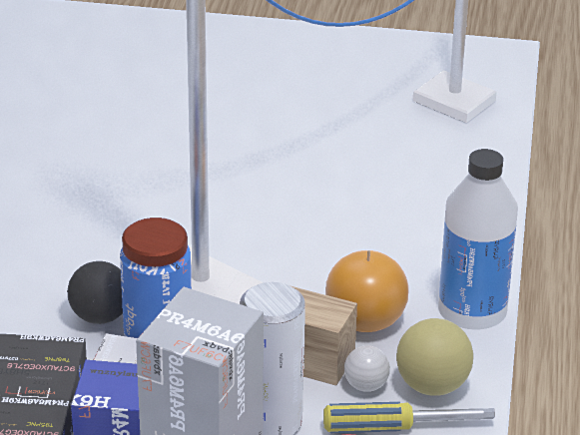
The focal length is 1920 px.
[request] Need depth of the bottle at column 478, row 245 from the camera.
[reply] 168 cm
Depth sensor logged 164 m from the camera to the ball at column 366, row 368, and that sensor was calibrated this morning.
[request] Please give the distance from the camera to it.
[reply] 164 m can't be right. It looks like about 164 cm.
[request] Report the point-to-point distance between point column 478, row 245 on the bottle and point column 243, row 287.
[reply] 23 cm
